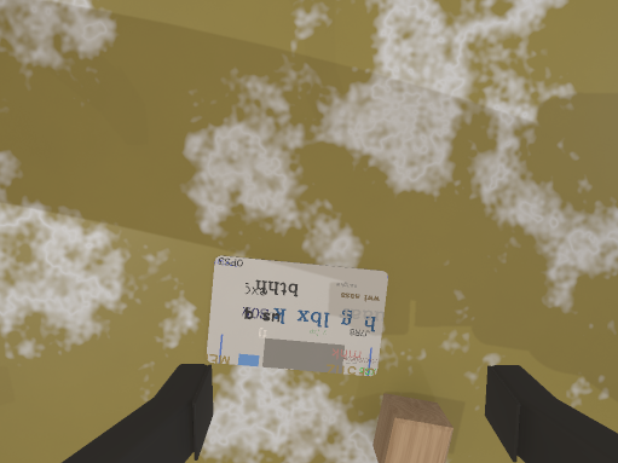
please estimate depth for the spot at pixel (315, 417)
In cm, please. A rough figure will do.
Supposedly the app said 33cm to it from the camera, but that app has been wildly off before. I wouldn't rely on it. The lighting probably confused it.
25cm

